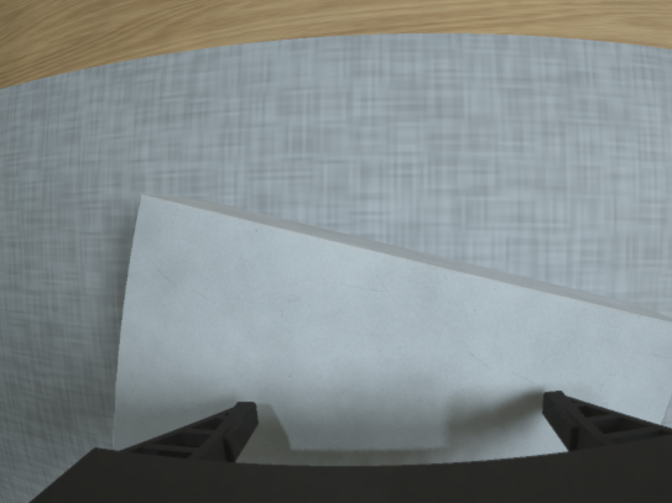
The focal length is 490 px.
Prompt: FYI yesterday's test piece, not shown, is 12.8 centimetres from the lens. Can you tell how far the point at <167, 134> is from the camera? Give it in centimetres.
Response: About 22.3 centimetres

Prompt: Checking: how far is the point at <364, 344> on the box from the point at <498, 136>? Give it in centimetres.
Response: About 10.6 centimetres

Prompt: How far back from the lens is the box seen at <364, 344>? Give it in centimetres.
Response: About 15.8 centimetres

